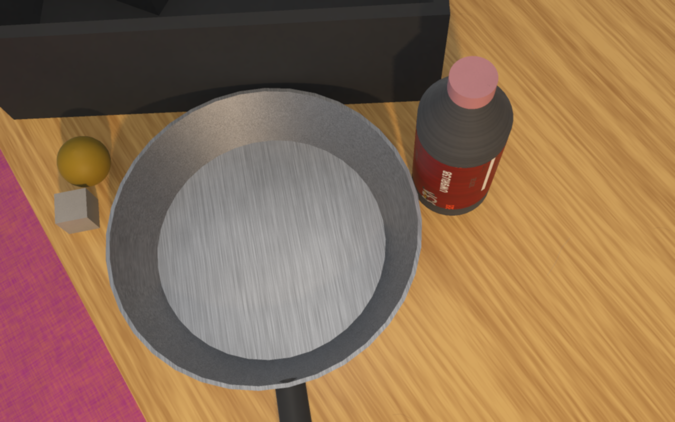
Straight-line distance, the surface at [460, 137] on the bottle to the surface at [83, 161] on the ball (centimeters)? ~30.4 cm
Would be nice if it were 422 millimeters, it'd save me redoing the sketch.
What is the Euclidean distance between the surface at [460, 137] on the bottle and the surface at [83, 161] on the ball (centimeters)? ~30.4 cm
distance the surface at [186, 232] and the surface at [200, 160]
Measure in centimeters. ~6.3 cm
